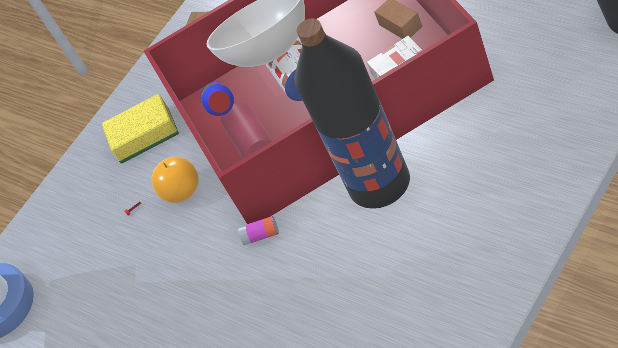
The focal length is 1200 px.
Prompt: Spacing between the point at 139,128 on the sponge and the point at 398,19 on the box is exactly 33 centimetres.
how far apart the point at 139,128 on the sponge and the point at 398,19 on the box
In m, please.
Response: 0.33

